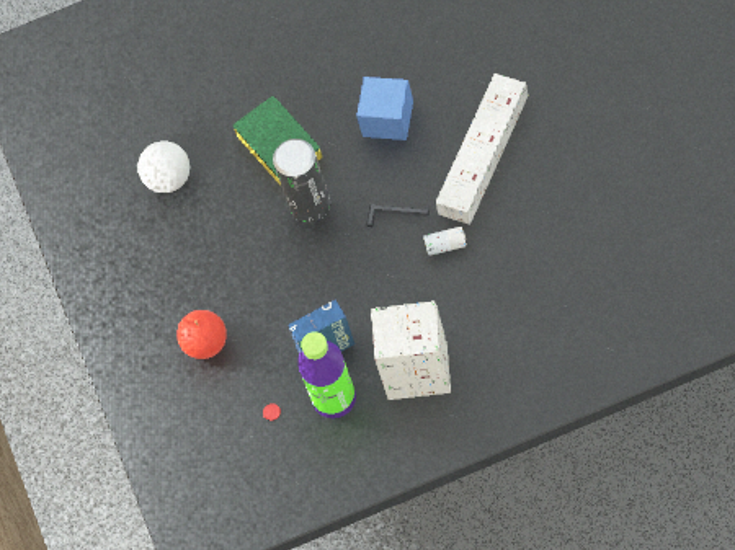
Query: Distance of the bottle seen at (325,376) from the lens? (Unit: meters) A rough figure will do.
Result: 3.4
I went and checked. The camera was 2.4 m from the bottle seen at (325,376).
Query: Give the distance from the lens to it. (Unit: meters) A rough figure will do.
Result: 2.4
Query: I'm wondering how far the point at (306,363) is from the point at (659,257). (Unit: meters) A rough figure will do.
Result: 0.3
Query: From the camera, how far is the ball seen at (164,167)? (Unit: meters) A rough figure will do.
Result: 2.6
